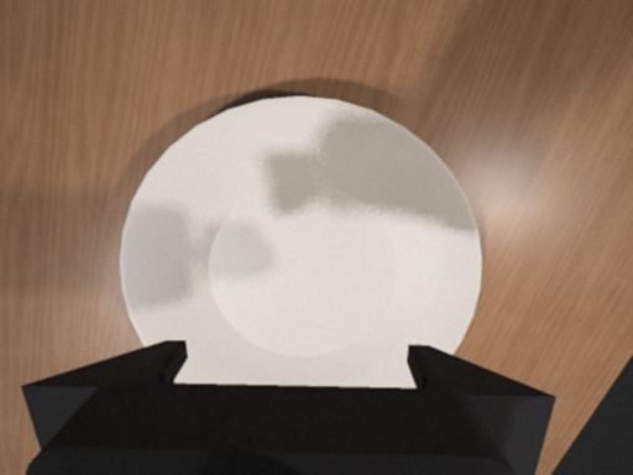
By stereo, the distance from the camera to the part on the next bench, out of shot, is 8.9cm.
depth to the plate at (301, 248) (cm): 22.6
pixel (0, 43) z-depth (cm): 19.1
